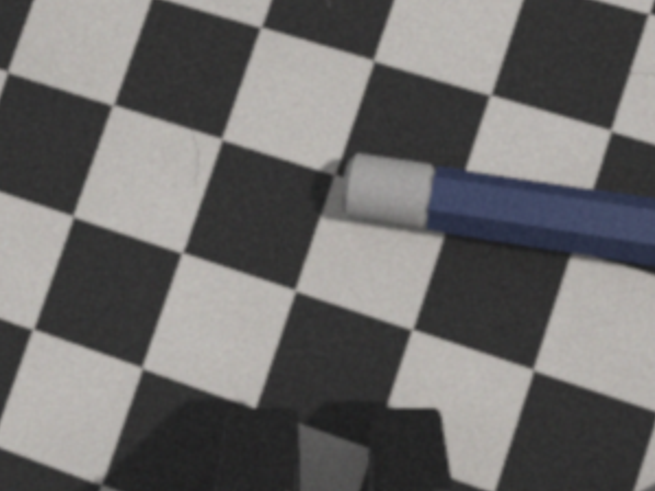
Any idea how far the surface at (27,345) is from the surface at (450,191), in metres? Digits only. 0.069
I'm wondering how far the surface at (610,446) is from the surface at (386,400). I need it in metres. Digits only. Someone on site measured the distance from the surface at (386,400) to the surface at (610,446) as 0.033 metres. 0.033
